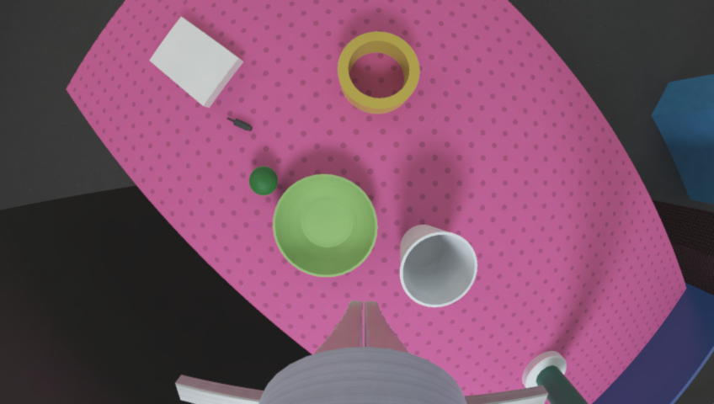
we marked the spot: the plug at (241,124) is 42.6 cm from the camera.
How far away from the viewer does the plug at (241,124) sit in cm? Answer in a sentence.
That's given as 42.6 cm.

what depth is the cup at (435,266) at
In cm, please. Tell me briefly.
Depth: 44.4 cm.

